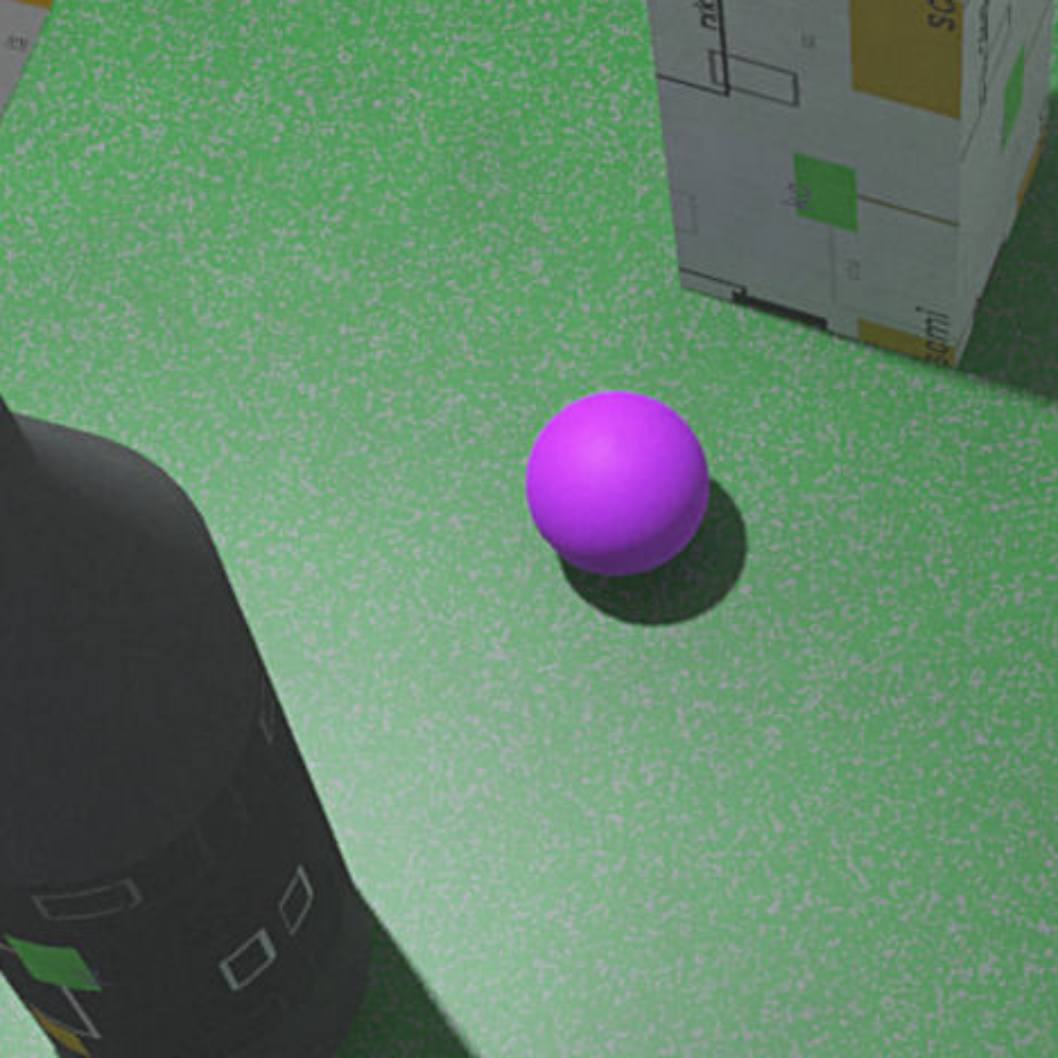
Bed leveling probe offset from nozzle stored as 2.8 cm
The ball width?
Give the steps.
Depth: about 78.8 cm
Edge pixels: (537, 443), (697, 523)
Size in the image = sqrt((697 - 537)^2 + (523 - 443)^2) = 179 px
Focal length: about 3440 px
True size = depth * size in the image / focal length = 78.8 * 179 / 3440 = 4.1 cm
